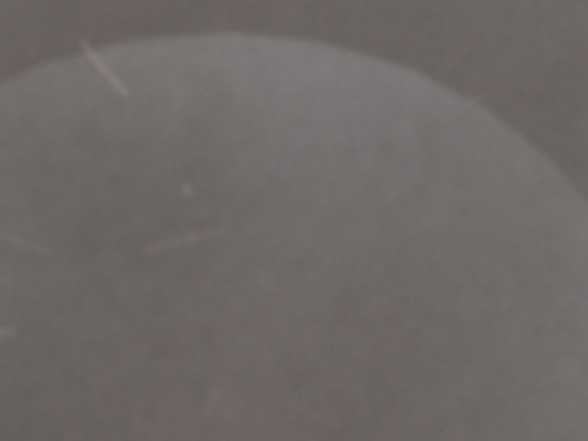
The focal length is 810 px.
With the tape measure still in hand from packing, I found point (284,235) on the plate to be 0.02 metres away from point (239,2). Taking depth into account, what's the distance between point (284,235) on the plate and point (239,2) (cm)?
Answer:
2
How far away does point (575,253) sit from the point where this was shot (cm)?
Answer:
7.5
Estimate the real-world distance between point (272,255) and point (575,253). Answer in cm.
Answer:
2.8
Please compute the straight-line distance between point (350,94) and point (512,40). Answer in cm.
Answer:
1.4
